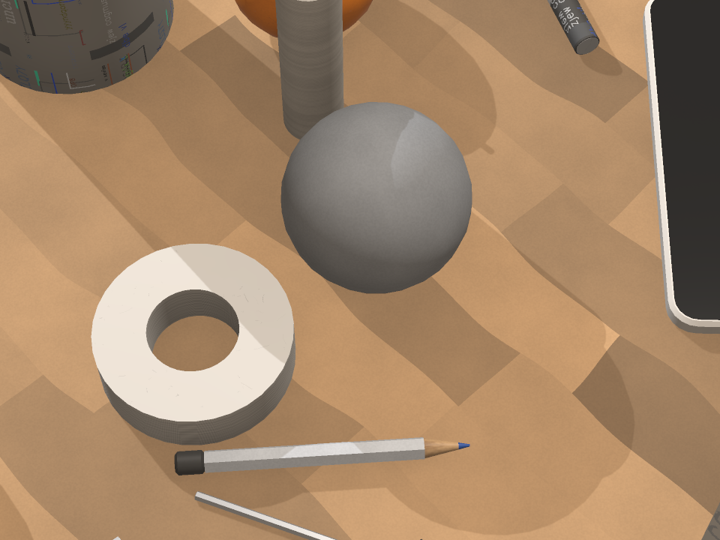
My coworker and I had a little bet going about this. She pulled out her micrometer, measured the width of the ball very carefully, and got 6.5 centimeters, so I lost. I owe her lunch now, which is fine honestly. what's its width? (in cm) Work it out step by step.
Real size = 6.5 cm (as stated)
So the width is 6.5 cm.
